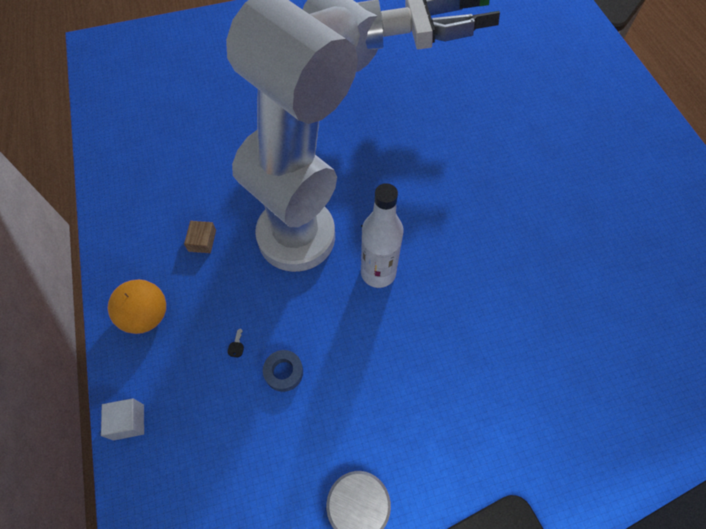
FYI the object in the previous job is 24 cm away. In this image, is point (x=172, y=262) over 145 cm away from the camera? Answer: No.
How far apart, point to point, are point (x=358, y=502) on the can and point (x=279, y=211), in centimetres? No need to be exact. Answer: 40 cm.
